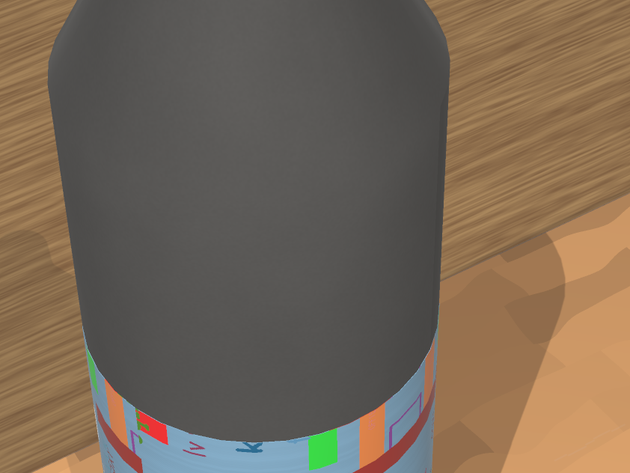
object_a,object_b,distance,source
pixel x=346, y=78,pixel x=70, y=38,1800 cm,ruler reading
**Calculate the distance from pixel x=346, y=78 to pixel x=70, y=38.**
About 6.3 cm, going by the photo. Is 1800 cm a typo?

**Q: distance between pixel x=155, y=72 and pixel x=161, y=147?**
Roughly 1.5 cm.

